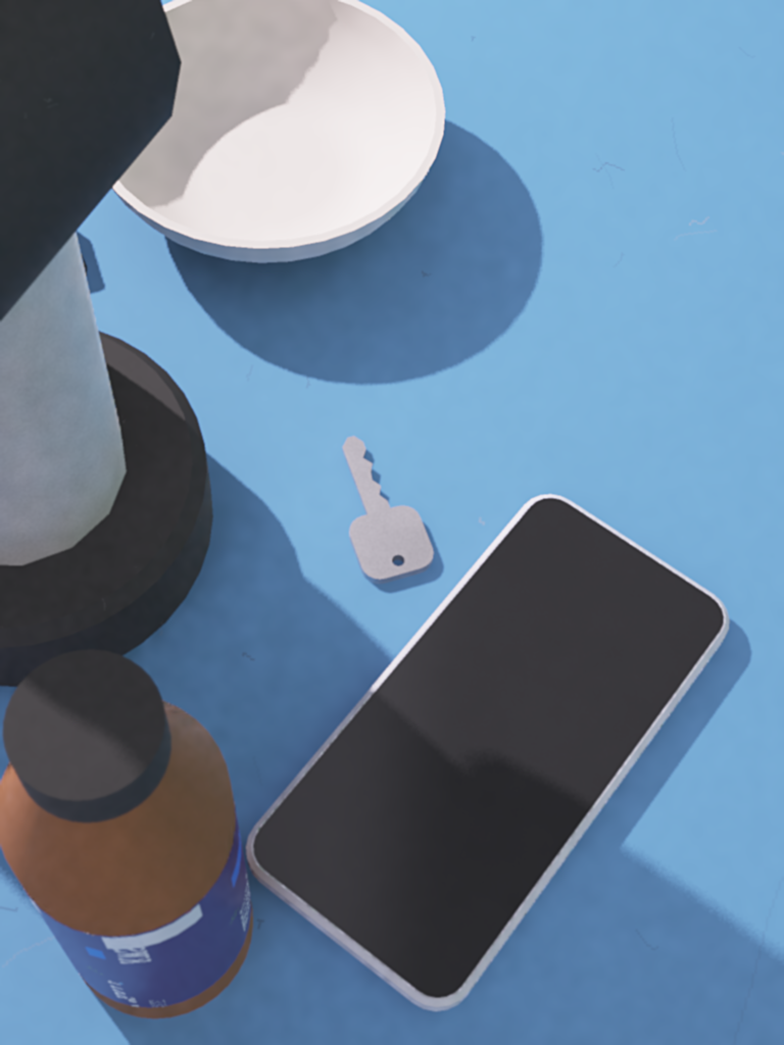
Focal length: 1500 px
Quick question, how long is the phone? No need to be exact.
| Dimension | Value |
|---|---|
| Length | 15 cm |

15 cm end to end.

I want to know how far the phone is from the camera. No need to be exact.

The depth is 43 cm.

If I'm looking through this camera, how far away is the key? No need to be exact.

That's 47 cm.

